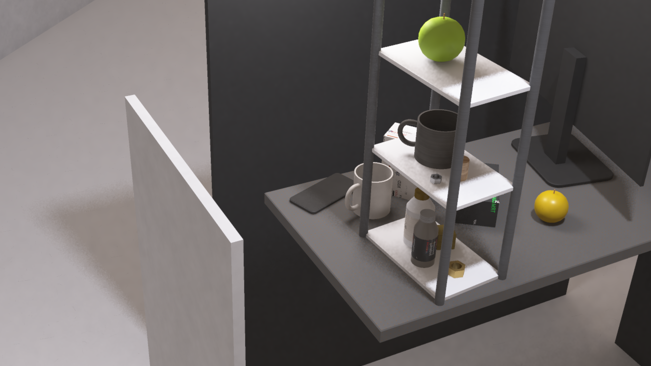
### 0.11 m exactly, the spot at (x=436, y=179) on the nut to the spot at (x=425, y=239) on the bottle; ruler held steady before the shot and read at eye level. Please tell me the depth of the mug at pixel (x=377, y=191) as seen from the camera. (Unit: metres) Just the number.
1.42

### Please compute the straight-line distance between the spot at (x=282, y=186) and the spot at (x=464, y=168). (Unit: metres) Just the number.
0.61

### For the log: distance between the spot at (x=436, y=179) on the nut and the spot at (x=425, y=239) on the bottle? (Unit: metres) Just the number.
0.11

